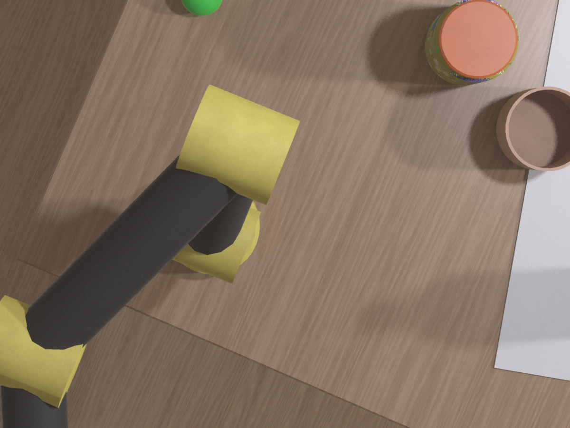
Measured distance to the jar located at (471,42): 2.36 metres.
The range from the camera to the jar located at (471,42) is 2.36 metres.
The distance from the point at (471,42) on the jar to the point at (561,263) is 0.36 metres.
